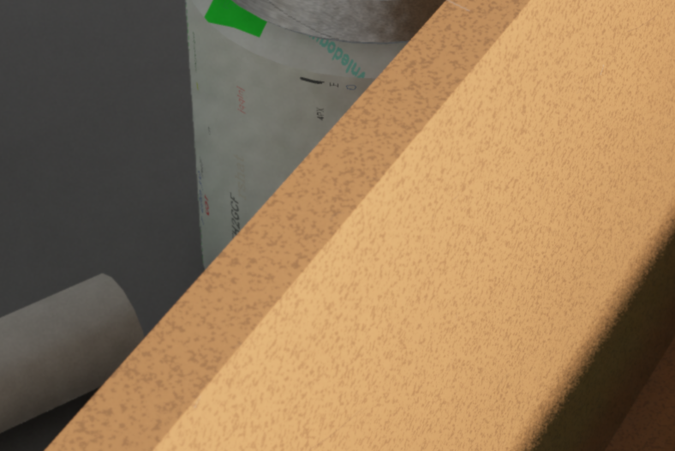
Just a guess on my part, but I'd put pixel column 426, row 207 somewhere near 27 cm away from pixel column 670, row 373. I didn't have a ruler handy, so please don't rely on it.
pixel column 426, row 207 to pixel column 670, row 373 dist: 19.8 cm.
